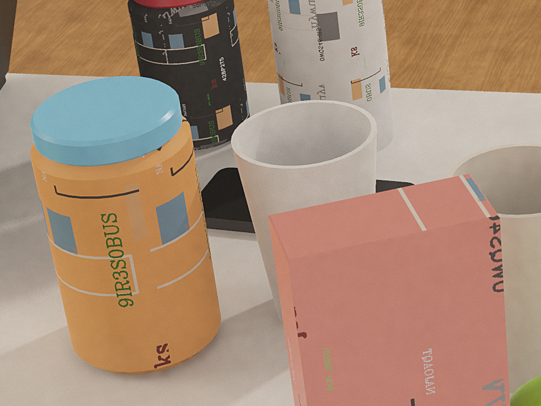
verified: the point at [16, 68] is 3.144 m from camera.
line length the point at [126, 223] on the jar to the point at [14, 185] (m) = 0.289
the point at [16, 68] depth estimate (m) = 3.144
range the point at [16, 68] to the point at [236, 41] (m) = 2.123
